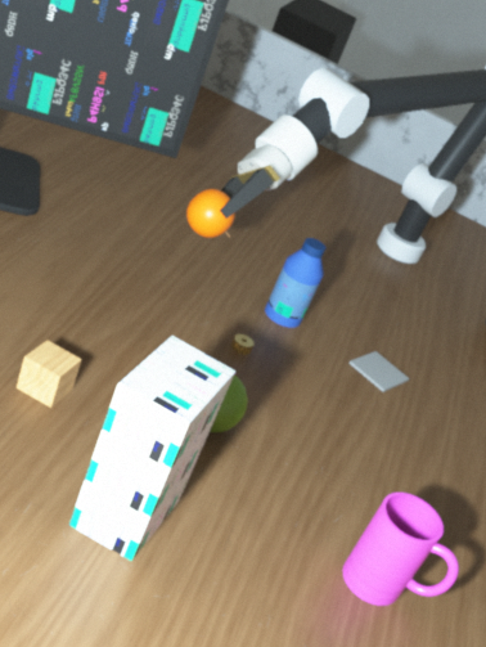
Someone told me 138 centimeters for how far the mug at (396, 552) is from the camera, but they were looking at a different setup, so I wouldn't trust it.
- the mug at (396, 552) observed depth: 84 centimeters.
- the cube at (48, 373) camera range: 94 centimeters.
